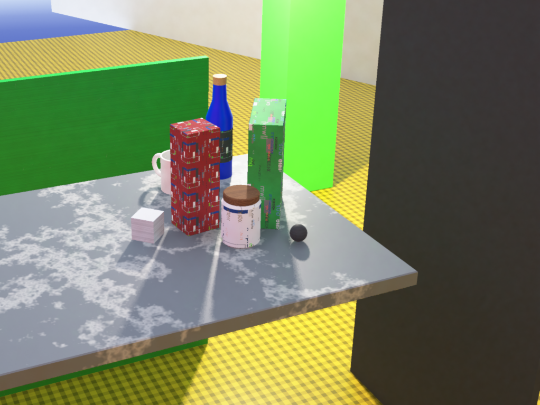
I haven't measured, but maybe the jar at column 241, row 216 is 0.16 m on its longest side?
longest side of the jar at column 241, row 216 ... 0.12 m
